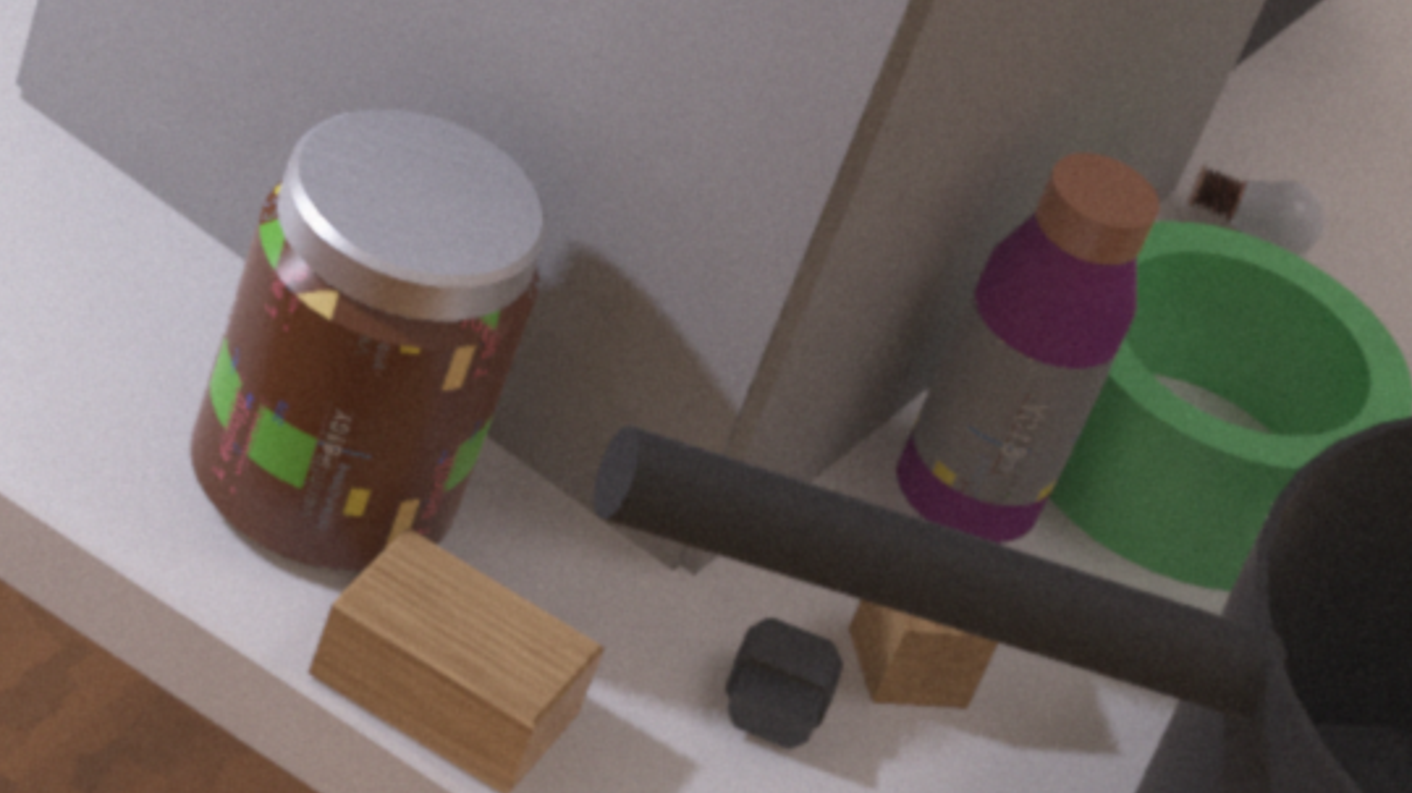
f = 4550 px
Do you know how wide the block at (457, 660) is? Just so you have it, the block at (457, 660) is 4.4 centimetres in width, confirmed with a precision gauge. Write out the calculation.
True size = 4.4 cm, as given
No estimate is needed, so the answer is 4.4 cm.
